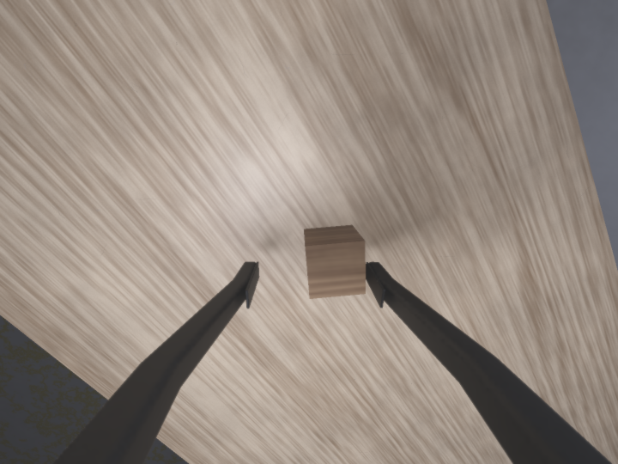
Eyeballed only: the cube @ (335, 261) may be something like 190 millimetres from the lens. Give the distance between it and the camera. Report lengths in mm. Approximately 171 millimetres.
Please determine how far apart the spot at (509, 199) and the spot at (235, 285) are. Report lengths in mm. Approximately 233 millimetres.
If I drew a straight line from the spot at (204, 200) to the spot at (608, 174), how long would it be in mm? Approximately 729 millimetres.
